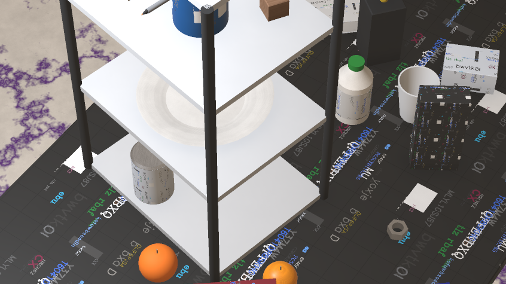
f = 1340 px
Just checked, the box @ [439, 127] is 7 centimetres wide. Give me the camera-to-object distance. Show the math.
True size ≈ 7.0 cm (given)
Edge pixels: (413, 123), (465, 131)
Apparent size = √((465 − 413)² + (131 − 123)²) = 53 px
Depth = focal length × true size / apparent size = 1340 × 7.0 / 53 = 177.0 cm
